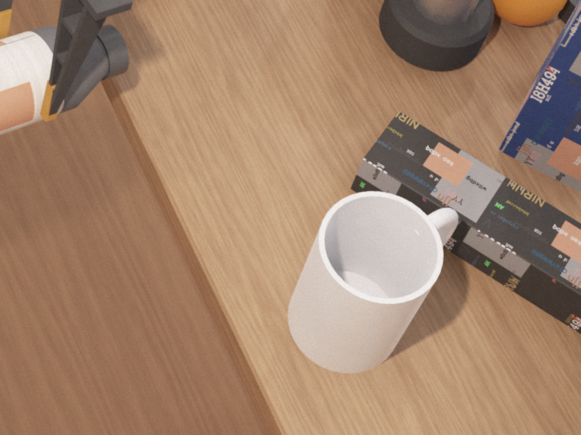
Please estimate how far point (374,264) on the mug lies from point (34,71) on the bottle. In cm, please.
It's about 23.5 cm.
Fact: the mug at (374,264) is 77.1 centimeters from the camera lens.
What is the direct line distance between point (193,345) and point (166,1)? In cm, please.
74.6 cm
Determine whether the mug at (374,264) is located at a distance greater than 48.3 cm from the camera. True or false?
True.
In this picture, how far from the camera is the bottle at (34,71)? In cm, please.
Depth: 68.5 cm.
